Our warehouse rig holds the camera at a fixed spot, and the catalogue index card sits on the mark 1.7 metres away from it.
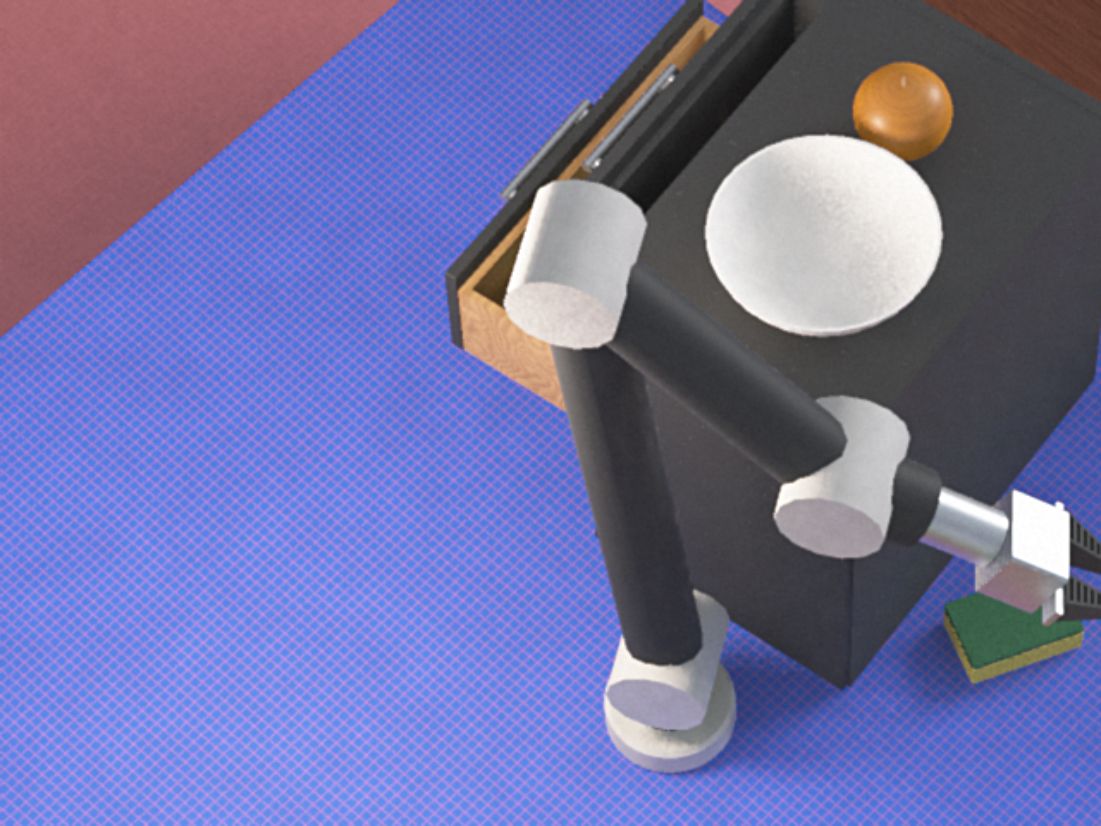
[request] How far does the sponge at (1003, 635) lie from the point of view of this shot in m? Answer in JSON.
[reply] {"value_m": 4.11}
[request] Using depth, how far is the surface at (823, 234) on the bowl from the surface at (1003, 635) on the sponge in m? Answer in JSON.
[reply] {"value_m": 0.44}
